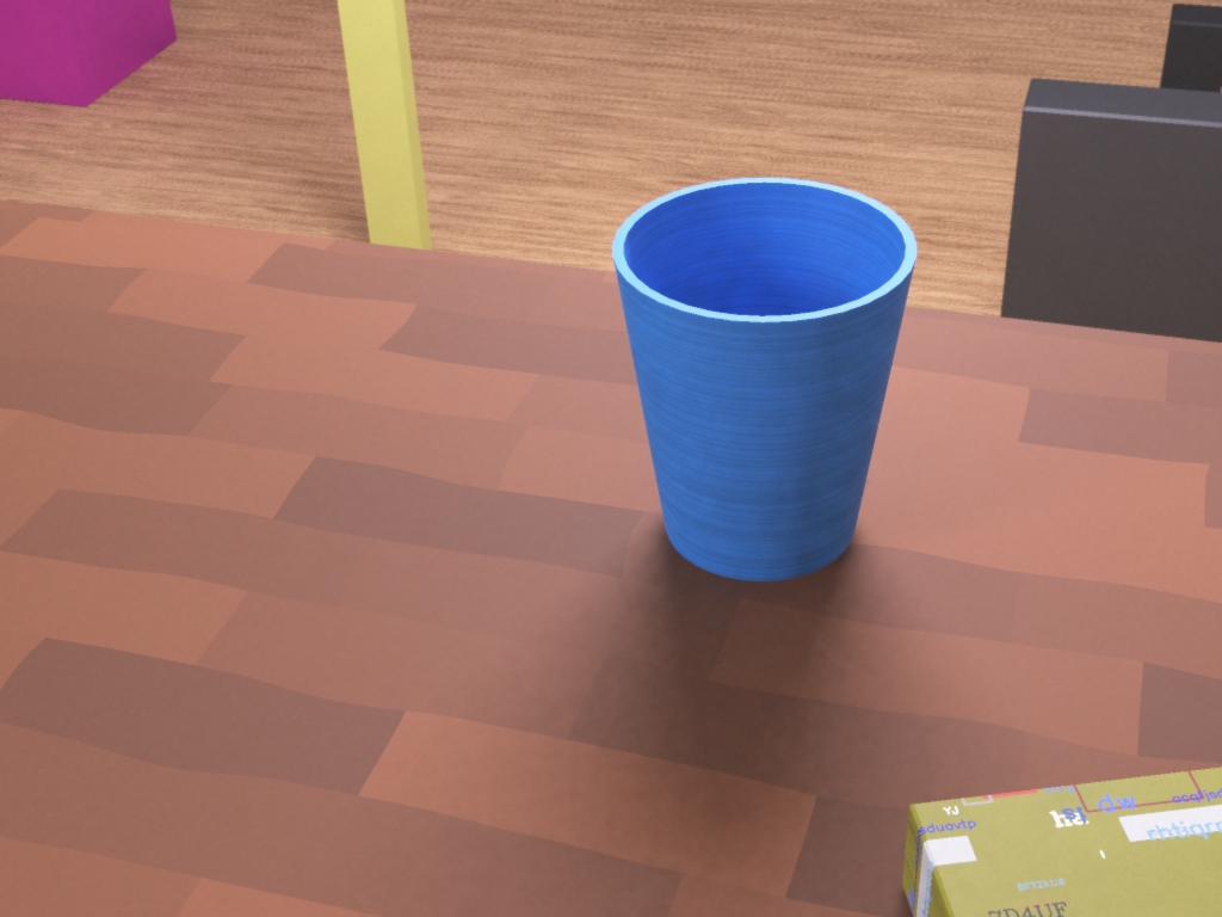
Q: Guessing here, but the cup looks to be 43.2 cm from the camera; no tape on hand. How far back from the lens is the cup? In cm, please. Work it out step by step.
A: True span ≈ 7.2 cm
Opposite edges: (630, 347), (882, 404)
Apparent span = √((882 − 630)² + (404 − 347)²) = 258 px
Focal length ≈ 1690 px
Distance from the camera = focal length × true span ÷ apparent span = 1690 × 7.2 ÷ 258 = 47.2 cm
